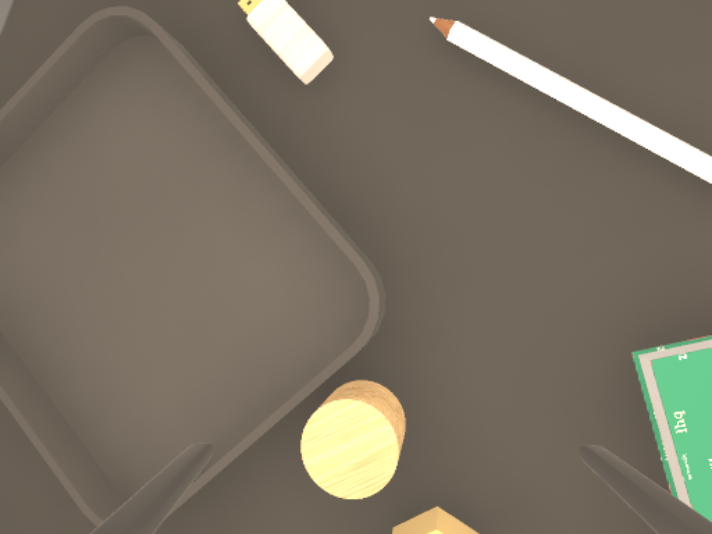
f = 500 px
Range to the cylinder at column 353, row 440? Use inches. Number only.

7.5

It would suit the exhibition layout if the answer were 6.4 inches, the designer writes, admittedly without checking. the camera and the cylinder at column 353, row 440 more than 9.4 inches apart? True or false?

False.

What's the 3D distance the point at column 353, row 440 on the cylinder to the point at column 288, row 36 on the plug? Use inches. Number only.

6.8

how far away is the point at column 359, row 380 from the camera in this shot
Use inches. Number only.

8.9

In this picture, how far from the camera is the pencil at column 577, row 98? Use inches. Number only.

8

